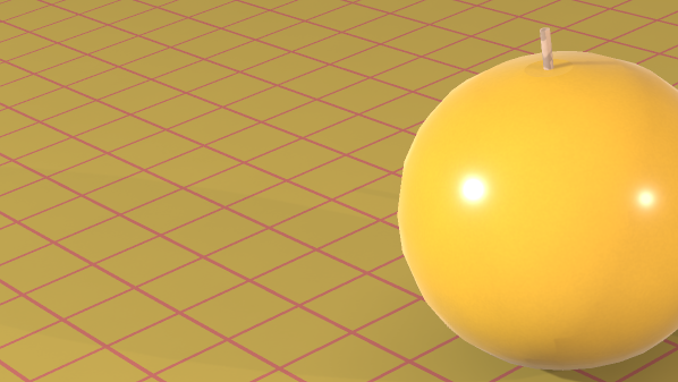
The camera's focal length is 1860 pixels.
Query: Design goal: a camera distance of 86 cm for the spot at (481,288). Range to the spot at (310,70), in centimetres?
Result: approximately 70.6 centimetres
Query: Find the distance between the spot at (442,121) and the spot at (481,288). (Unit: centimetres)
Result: approximately 4.4 centimetres
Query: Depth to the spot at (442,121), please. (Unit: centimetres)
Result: approximately 46.1 centimetres
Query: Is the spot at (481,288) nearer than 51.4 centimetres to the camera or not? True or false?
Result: true
